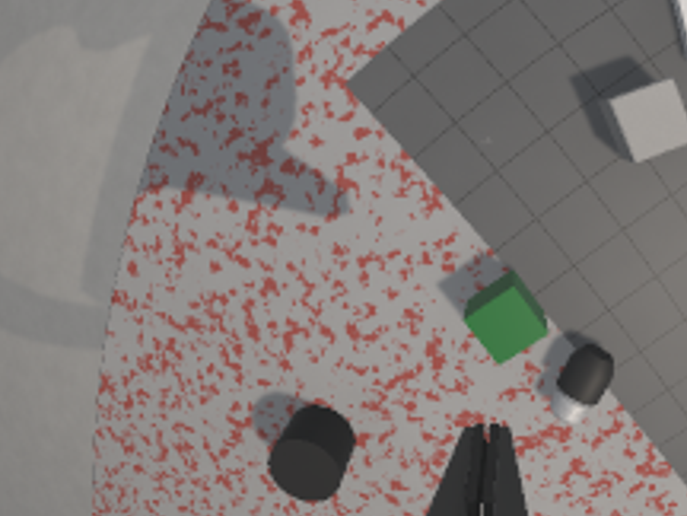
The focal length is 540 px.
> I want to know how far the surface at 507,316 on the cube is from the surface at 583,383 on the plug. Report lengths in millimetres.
45
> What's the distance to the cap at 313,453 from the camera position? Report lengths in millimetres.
237
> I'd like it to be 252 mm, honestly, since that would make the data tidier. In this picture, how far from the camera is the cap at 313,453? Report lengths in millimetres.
237
